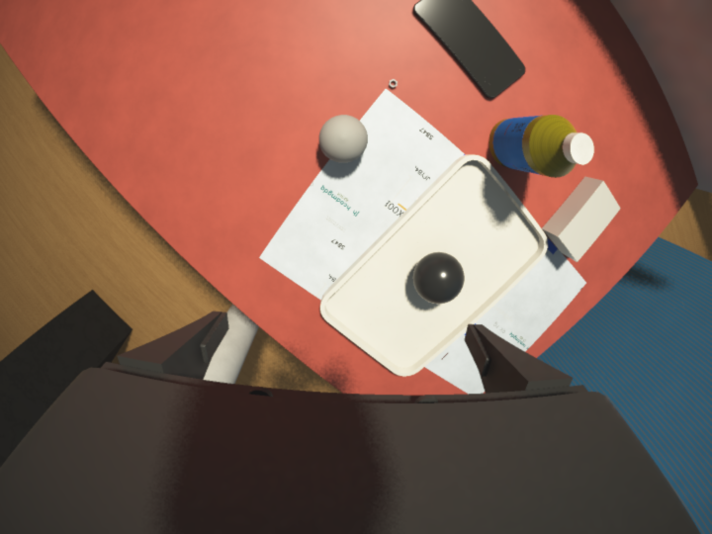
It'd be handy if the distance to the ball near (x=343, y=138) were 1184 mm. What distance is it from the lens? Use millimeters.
357 mm.
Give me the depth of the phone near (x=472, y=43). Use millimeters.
360 mm.
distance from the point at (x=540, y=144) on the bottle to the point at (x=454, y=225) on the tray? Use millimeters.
172 mm.
